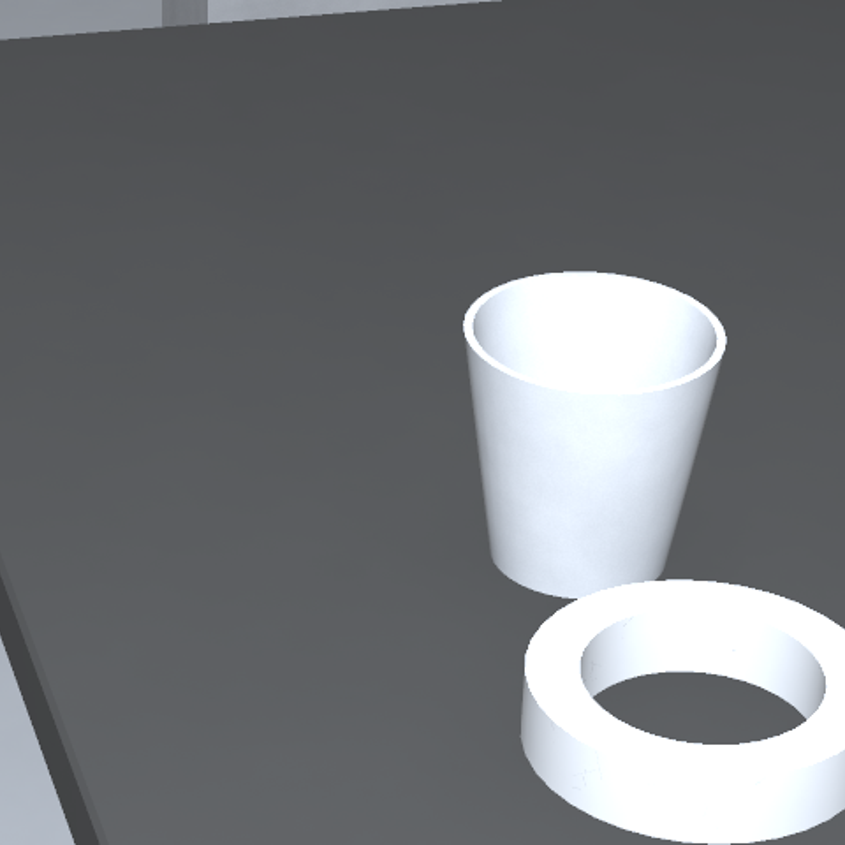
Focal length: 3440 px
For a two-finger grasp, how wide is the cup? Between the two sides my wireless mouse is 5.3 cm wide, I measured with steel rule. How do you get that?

Depth ≈ 112.1 cm
Endpoints: (477, 445), (704, 419)
Span in pixels = √((704 - 477)² + (445 - 419)²) = 228 px
Real span = depth × span in pixels / focal length = 112.1 × 228 / 3440 = 7.4 cm
